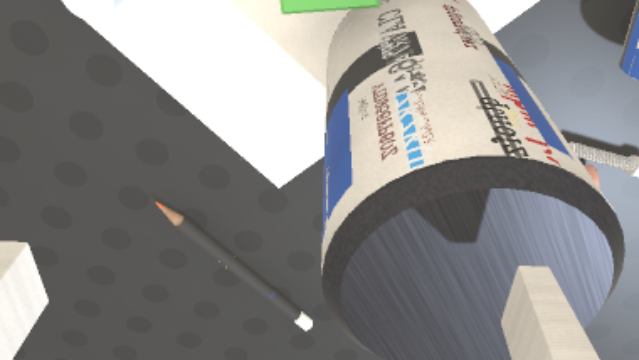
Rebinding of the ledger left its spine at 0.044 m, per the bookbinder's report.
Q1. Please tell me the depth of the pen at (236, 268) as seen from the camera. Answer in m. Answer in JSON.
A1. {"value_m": 0.279}

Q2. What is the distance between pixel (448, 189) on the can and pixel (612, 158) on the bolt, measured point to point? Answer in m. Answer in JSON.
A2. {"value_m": 0.173}

